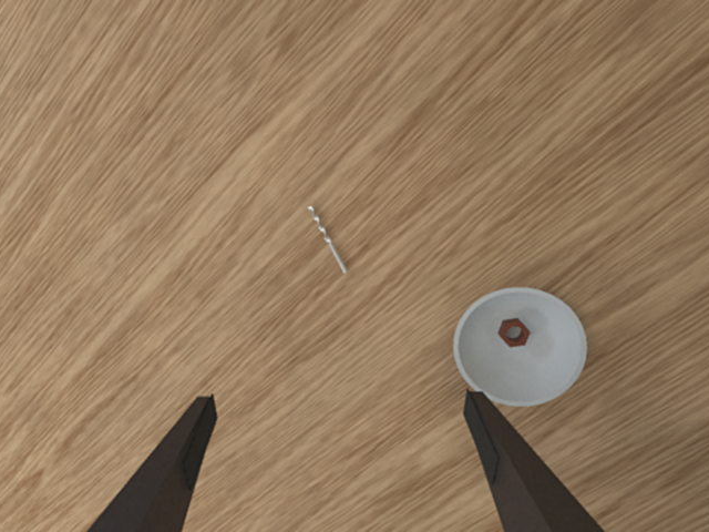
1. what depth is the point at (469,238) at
Roughly 25.7 cm.
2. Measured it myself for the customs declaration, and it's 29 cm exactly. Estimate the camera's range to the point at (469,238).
29 cm.
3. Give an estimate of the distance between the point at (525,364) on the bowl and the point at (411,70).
Roughly 23.1 cm.
